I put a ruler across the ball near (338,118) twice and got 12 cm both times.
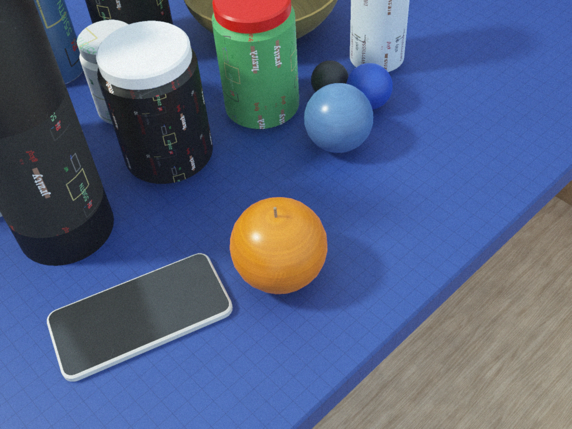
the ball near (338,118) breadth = 12 cm
